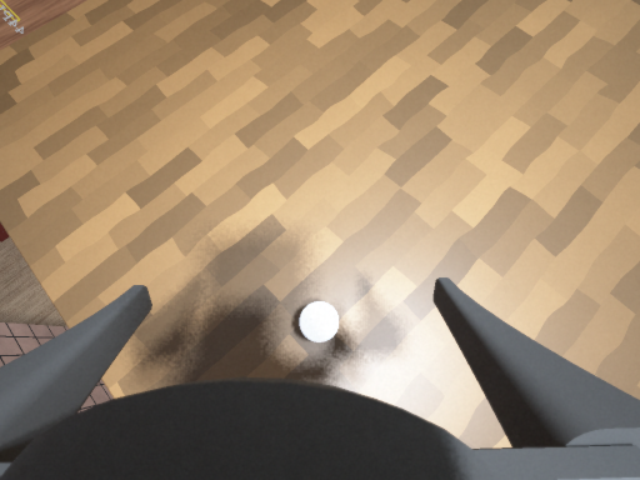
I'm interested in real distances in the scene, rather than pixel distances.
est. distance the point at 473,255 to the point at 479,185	73 mm
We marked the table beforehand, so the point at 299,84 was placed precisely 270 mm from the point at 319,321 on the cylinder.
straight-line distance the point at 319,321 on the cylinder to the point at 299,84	270 mm
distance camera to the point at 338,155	317 mm
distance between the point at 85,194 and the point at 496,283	406 mm
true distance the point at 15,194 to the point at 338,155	335 mm
